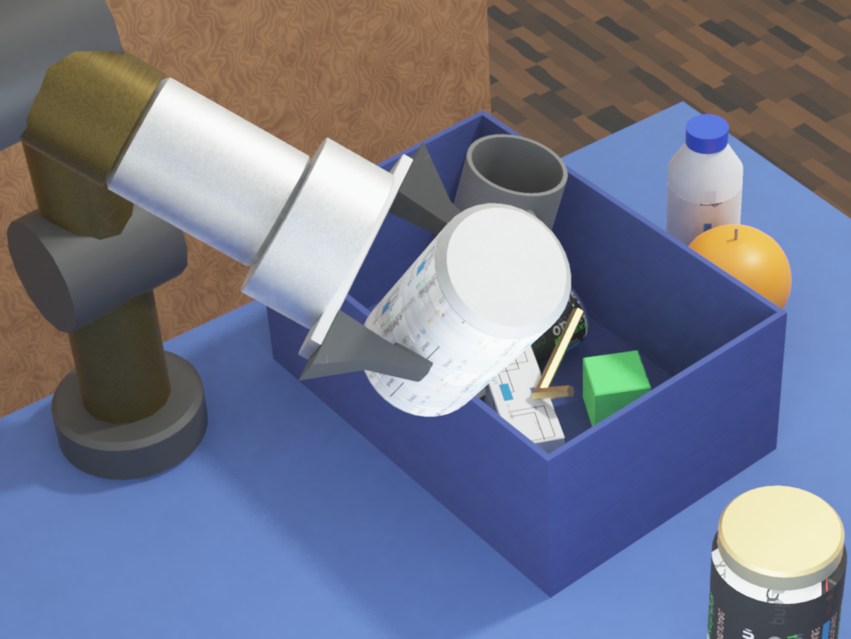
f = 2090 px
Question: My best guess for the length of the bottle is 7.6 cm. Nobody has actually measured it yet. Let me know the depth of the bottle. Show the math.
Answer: Physical size ~ 8.5 cm
Endpoints: (703, 232), (707, 114)
Size in the image = sqrt((707 - 703)**2 + (232 - 114)**2) = 118 px
Distance from the camera = focal length * physical size / size in the image = 2090 * 8.5 / 118 = 150.6 cm
